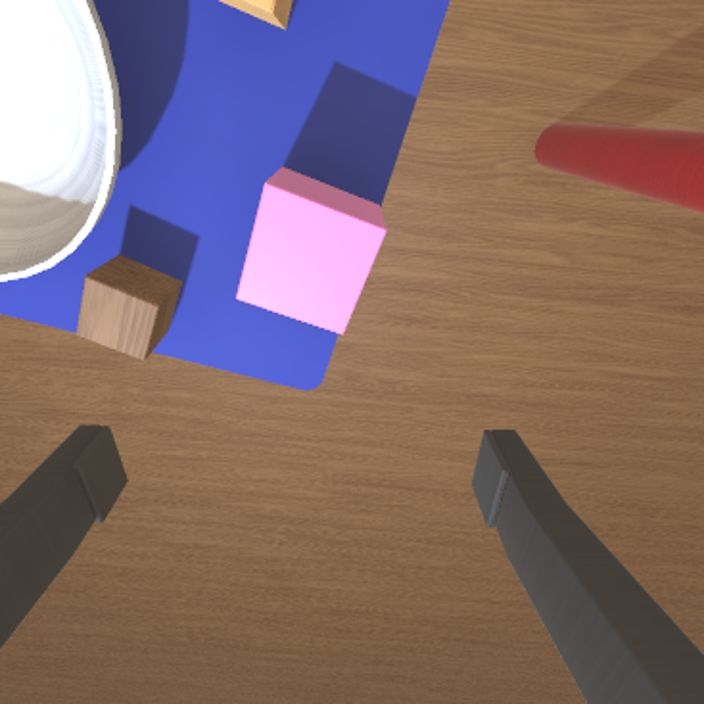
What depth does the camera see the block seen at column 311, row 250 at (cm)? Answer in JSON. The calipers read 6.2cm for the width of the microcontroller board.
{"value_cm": 17.9}
